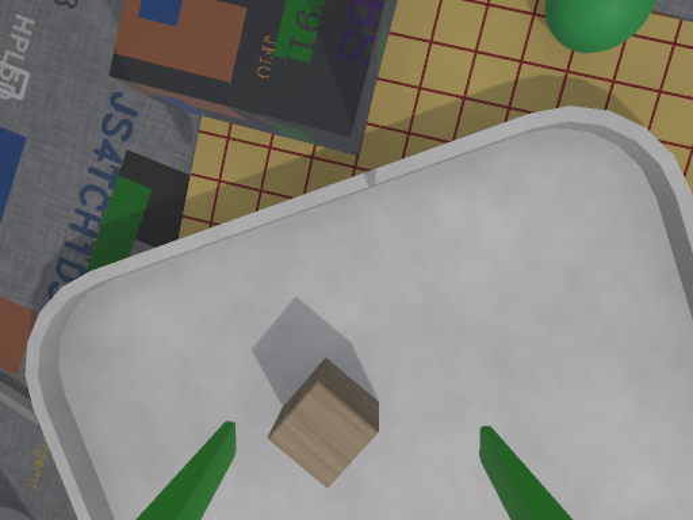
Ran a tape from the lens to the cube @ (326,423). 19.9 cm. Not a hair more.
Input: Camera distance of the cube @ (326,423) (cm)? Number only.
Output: 19.9
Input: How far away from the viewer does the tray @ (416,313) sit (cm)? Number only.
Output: 22.6
